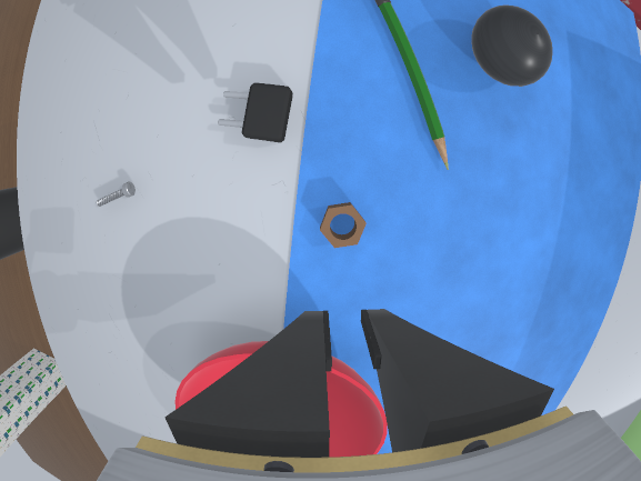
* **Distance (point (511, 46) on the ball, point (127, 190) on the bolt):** 27.1 cm
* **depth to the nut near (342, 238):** 19 cm
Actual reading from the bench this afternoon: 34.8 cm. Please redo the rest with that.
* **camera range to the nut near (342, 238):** 34.8 cm
